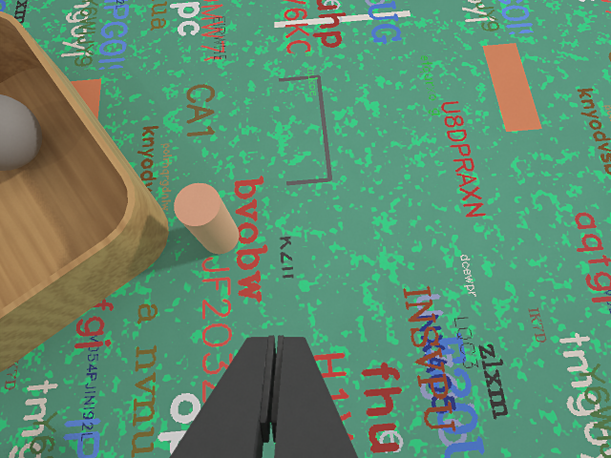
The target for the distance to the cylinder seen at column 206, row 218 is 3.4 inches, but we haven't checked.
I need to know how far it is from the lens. 6.9 inches.
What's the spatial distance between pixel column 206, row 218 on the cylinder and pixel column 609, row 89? 9.7 inches.
